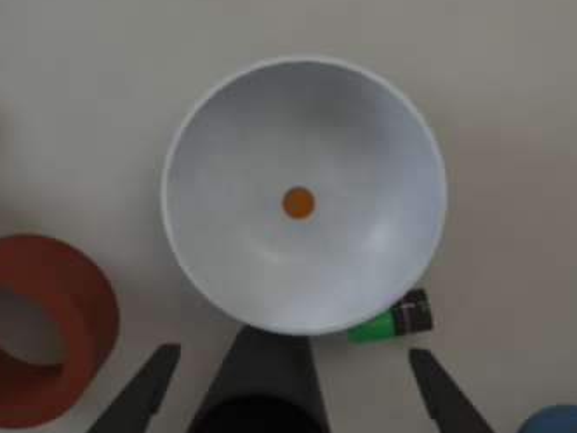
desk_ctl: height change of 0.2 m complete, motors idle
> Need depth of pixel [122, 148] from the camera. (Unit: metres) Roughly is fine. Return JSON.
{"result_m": 0.33}
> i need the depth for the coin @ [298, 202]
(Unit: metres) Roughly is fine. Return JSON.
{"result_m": 0.33}
